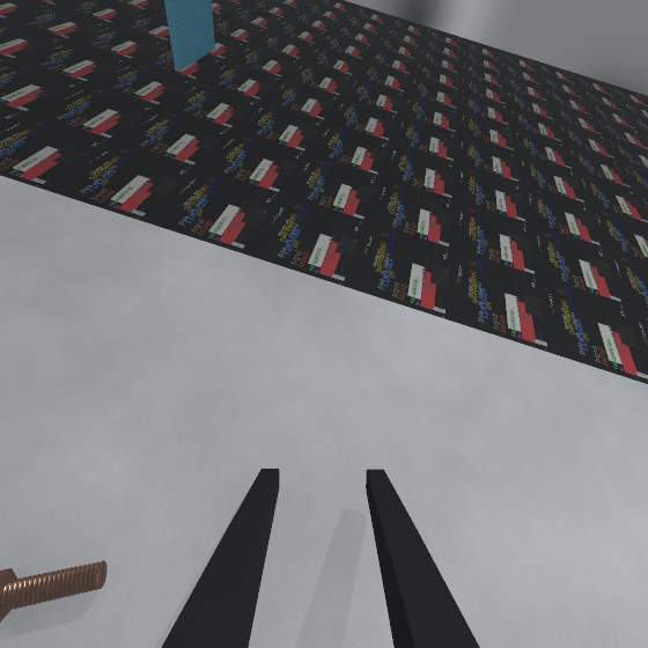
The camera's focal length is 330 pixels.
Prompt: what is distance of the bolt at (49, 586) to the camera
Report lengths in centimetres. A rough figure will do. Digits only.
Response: 10

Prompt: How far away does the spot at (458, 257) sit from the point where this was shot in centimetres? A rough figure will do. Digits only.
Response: 133

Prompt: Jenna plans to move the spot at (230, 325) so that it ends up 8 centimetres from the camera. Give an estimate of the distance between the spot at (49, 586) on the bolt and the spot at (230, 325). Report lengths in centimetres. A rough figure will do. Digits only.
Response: 12

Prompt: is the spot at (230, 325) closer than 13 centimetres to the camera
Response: no

